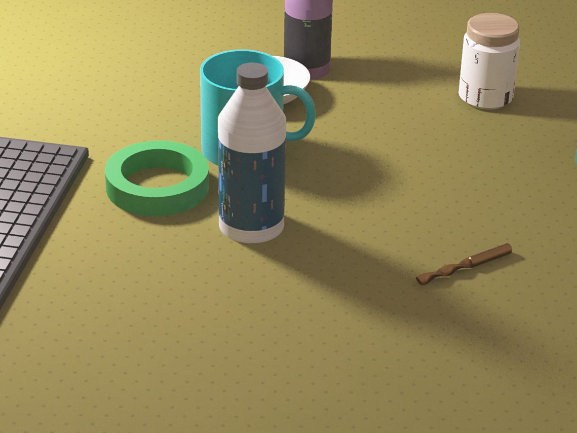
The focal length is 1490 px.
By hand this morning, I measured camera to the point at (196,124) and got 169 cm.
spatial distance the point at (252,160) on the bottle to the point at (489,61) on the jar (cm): 38
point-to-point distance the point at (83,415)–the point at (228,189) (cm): 30
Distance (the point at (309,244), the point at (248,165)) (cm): 11
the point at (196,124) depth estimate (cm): 169
